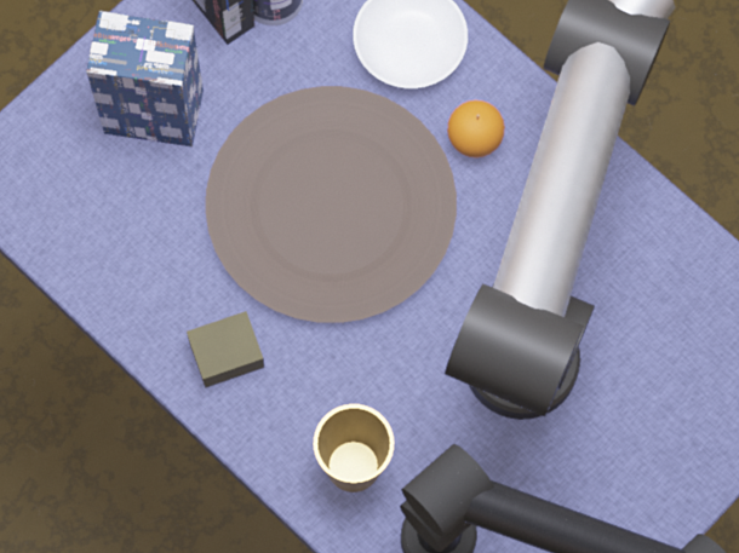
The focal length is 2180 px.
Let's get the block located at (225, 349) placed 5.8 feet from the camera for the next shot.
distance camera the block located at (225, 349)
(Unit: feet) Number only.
7.4

